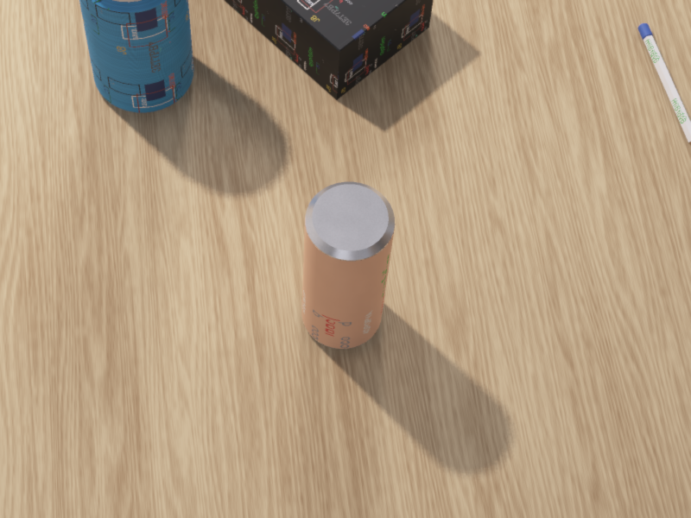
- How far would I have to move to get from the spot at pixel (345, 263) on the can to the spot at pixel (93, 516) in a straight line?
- About 22.7 cm apart.
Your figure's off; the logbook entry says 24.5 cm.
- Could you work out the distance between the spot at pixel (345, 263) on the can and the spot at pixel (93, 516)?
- 24.5 cm, going by the figure you gave.
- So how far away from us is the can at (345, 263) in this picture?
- It's 94.8 cm away.
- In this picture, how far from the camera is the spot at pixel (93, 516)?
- That's 100.5 cm.
